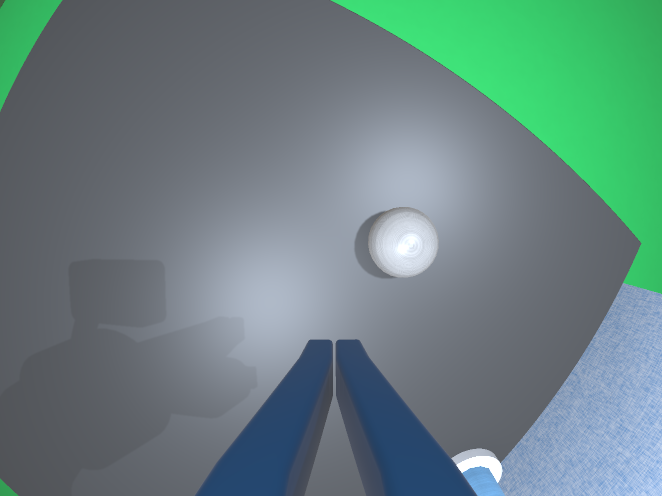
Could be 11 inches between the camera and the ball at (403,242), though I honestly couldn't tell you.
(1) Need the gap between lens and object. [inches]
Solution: 11.8
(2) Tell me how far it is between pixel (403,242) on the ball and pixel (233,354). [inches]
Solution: 8.9
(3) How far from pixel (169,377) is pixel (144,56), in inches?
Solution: 15.2
